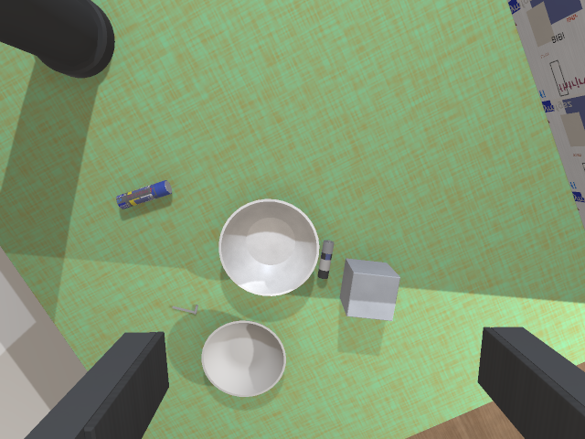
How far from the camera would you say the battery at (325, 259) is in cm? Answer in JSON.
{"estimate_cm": 42.7}
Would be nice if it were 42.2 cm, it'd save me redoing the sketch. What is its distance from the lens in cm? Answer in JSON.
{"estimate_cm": 42.7}
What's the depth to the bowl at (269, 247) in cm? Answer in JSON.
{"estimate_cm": 43.4}
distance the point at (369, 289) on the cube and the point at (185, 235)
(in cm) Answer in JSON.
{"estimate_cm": 24.6}
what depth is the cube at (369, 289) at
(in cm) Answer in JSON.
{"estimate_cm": 39.1}
